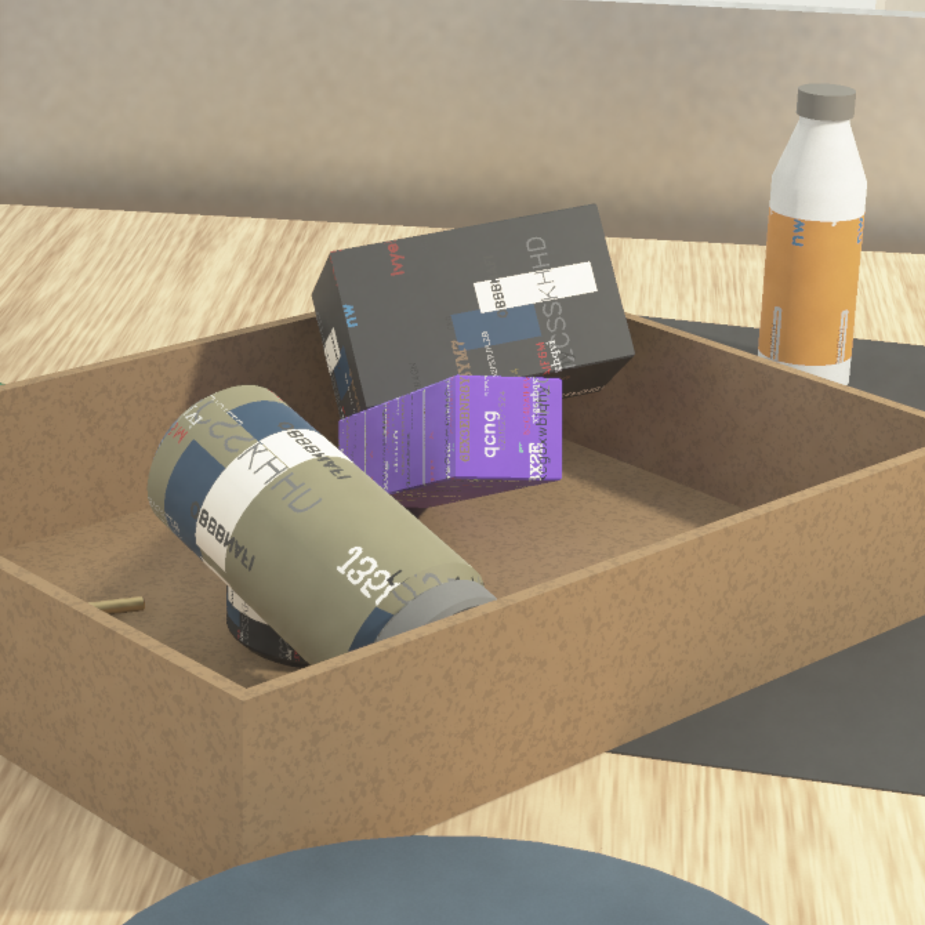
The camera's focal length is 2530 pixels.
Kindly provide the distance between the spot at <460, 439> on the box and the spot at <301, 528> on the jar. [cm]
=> 8cm
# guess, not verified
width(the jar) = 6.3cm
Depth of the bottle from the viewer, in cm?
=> 131.1cm
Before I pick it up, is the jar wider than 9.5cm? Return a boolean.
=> false
